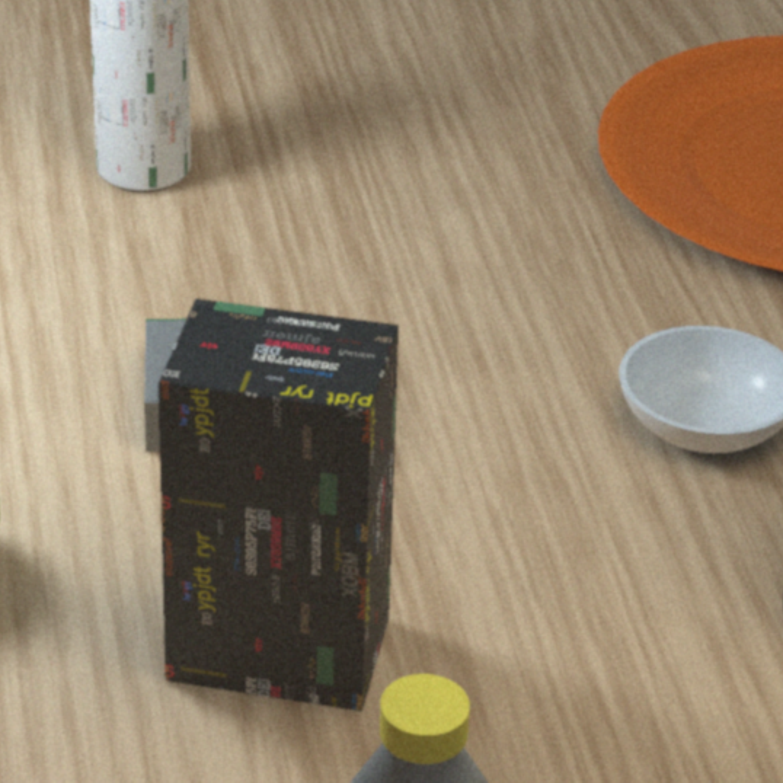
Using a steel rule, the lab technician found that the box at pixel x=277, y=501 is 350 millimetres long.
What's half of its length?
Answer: 175 millimetres.
